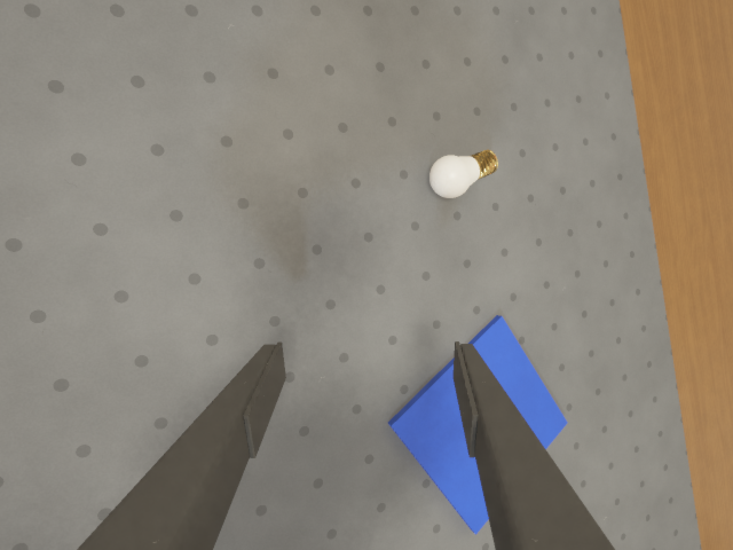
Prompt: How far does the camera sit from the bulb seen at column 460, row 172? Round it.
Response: 0.22 m

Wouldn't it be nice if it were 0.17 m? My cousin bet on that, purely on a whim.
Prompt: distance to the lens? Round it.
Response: 0.22 m

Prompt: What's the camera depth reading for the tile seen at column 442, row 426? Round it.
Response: 0.24 m

